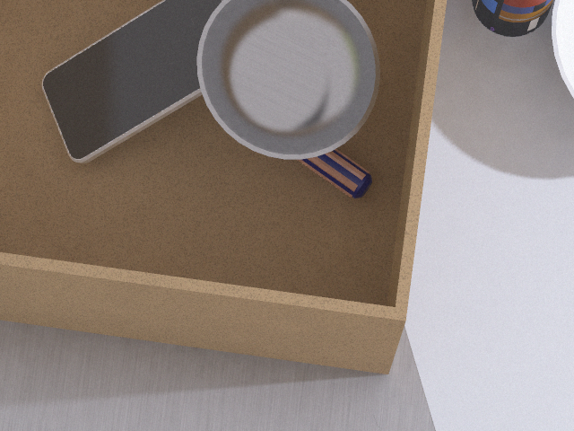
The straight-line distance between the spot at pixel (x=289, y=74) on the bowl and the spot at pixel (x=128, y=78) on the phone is 109 mm.
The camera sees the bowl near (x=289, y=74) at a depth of 1184 mm.
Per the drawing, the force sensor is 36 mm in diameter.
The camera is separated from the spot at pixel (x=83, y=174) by 1235 mm.
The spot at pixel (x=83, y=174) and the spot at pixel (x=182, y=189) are 66 mm apart.
